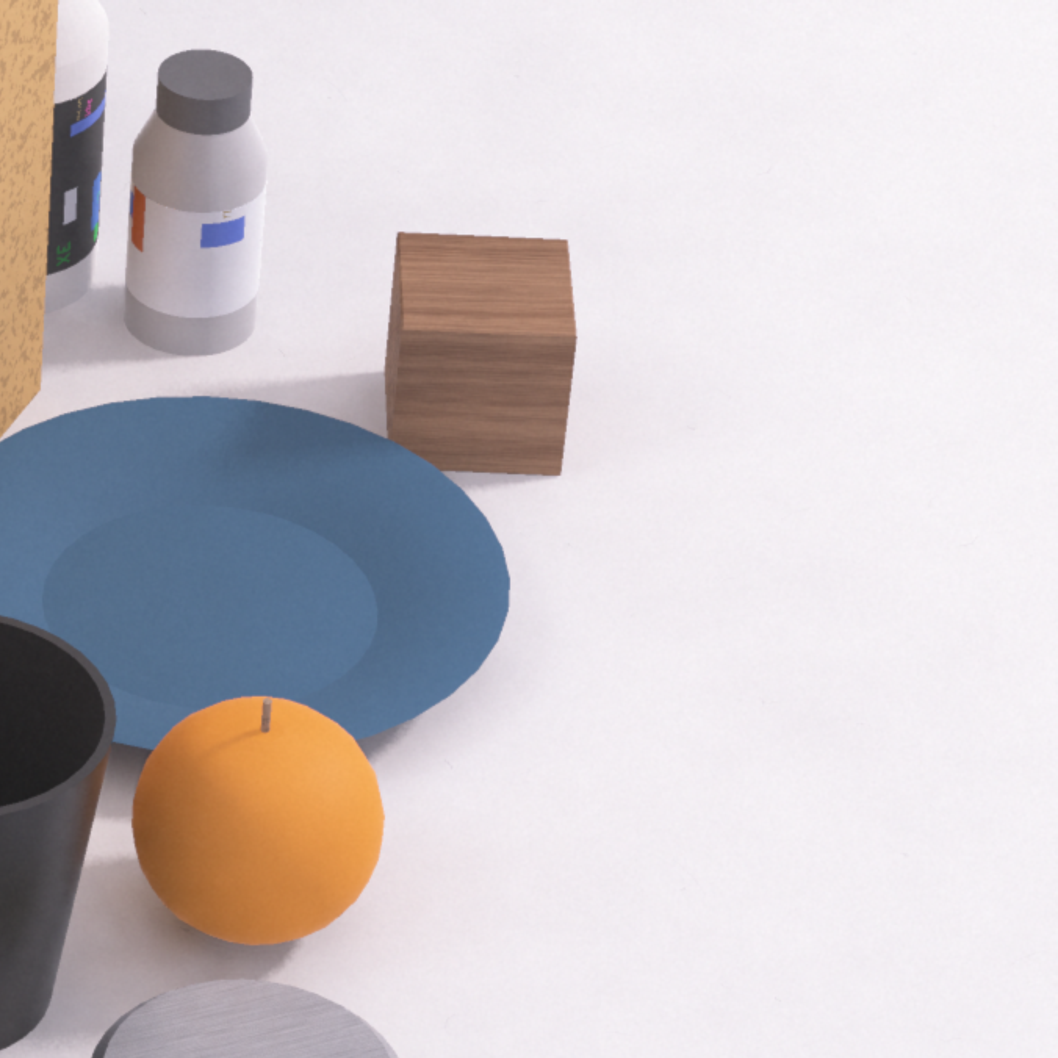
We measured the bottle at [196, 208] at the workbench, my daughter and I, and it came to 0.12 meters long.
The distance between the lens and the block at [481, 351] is 2.02 meters.
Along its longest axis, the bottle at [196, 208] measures 0.12 meters.
